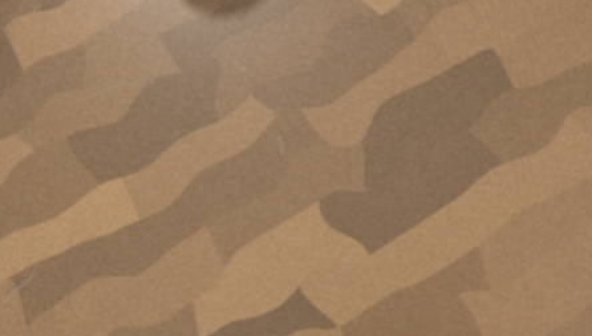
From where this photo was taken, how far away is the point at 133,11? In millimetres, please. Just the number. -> 219
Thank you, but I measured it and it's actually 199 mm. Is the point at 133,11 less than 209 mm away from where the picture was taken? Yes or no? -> yes
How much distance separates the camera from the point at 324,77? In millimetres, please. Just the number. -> 185
